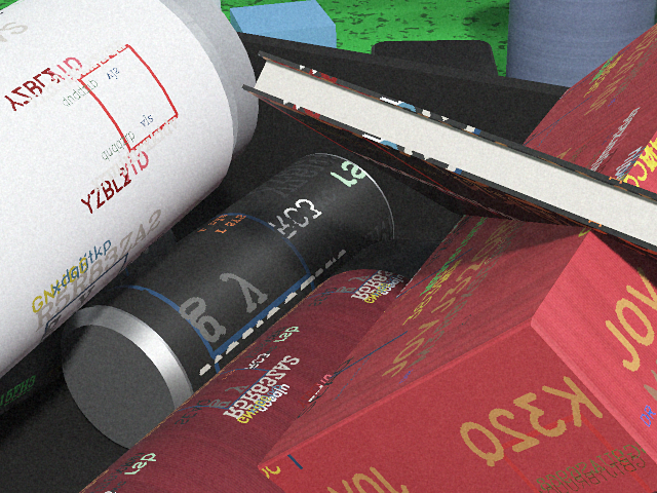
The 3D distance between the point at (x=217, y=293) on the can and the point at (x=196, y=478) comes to 11 centimetres.
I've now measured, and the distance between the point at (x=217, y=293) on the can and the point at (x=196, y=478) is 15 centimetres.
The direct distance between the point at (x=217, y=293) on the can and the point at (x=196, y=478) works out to 15 centimetres.
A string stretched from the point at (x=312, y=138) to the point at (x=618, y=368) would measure 43 centimetres.
